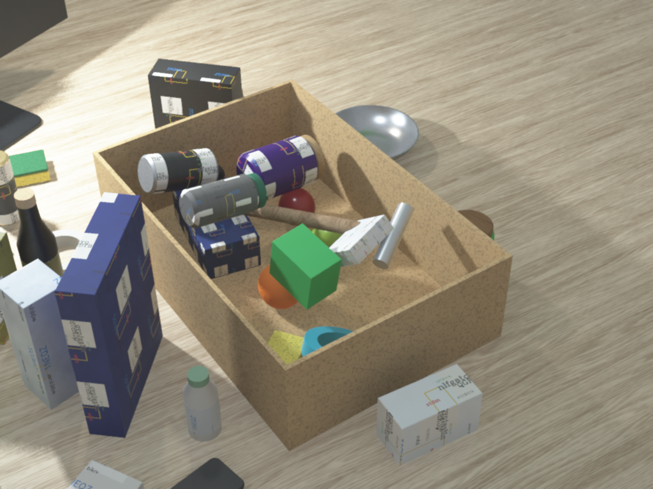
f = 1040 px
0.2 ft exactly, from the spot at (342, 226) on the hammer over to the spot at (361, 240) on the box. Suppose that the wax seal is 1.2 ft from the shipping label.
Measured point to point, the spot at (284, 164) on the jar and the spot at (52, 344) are 1.2 ft apart.
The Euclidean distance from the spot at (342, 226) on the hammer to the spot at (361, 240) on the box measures 0.2 ft.
